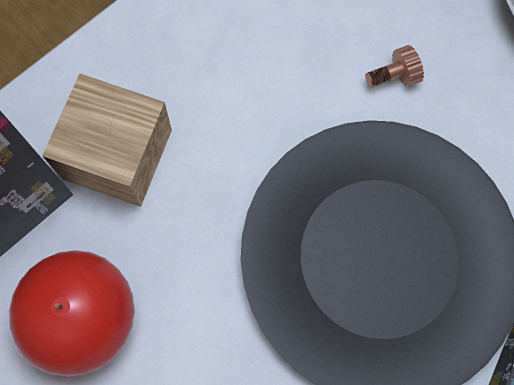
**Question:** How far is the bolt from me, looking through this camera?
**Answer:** 22.4 inches.

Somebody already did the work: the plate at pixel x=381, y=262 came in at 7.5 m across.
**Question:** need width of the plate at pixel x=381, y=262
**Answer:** Roughly 7.5 inches. The 7.5 m figure must have the wrong number or unit.

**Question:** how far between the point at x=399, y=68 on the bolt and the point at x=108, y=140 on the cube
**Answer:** 8.4 inches.

